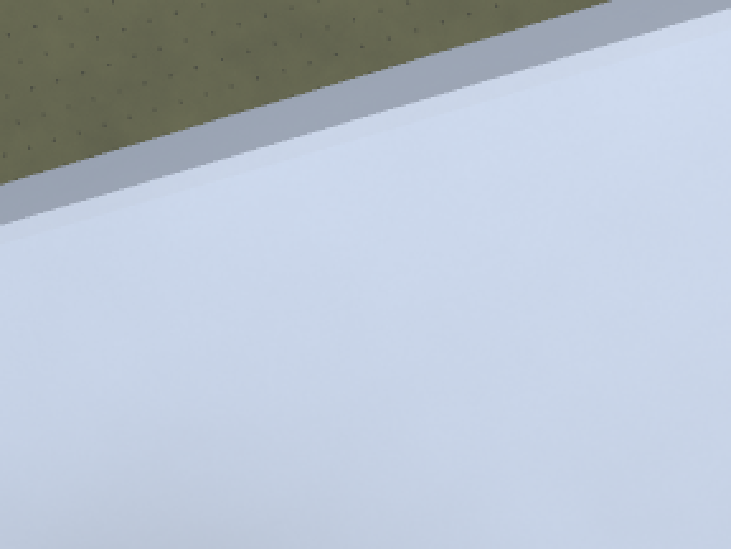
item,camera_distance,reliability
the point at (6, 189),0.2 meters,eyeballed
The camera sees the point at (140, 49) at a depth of 0.829 meters.
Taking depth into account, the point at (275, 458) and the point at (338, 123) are 0.049 meters apart.
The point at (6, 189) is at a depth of 0.187 meters.
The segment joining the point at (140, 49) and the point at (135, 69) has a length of 0.014 meters.
